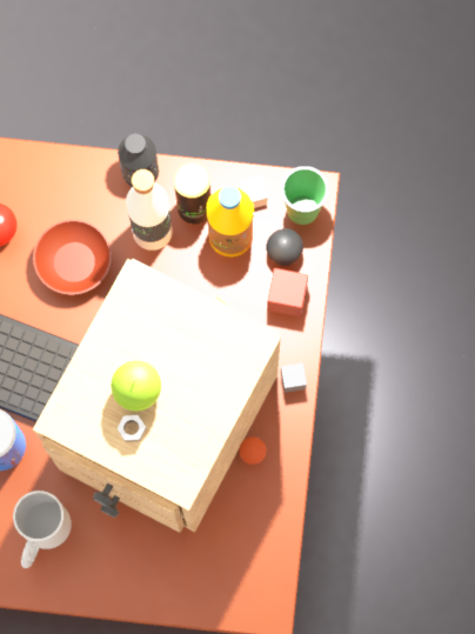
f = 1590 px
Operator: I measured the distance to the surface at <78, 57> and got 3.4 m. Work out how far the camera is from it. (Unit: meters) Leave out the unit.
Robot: 3.4
